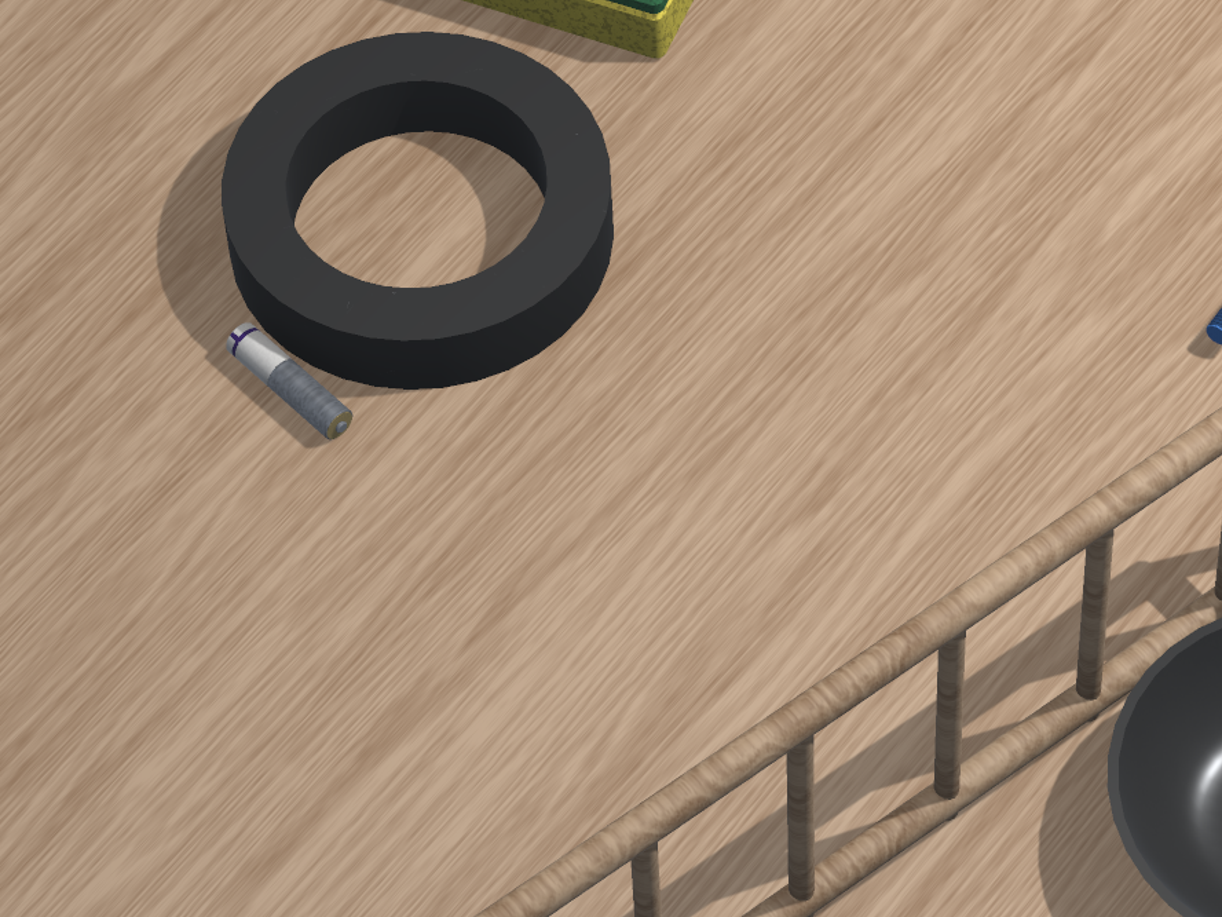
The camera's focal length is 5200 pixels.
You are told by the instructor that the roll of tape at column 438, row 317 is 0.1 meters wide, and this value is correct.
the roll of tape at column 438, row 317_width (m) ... 0.1
